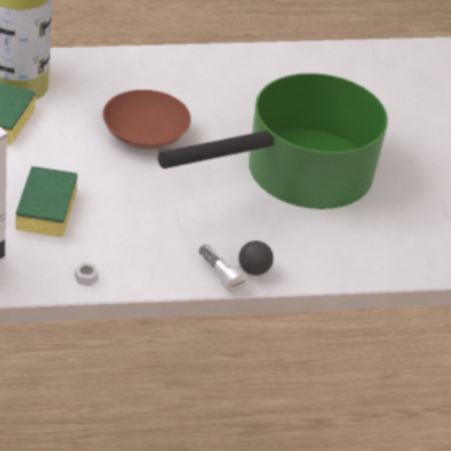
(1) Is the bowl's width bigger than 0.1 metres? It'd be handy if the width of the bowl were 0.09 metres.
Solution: Yes
